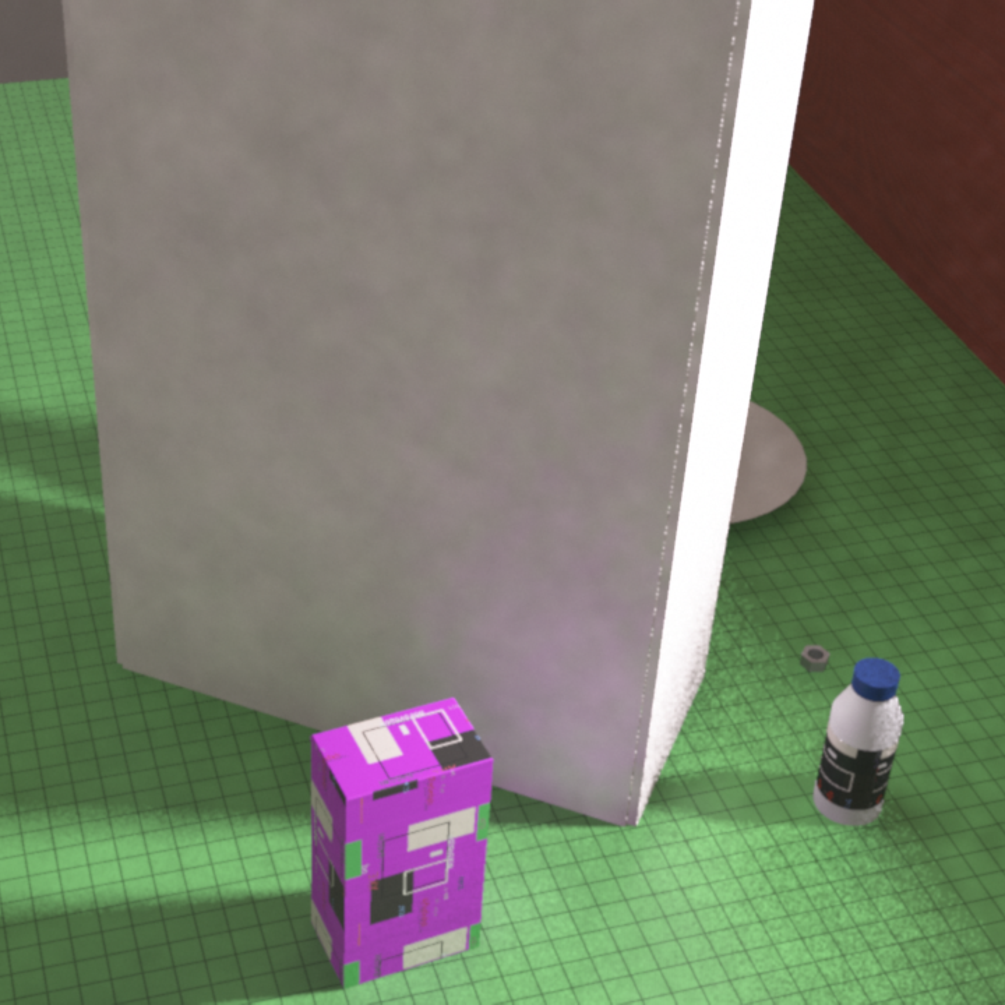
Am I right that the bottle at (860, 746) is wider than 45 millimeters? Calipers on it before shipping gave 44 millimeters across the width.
No.

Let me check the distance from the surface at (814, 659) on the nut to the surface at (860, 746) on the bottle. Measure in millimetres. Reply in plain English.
Straight-line distance, the surface at (814, 659) on the nut to the surface at (860, 746) on the bottle: 168 millimeters.

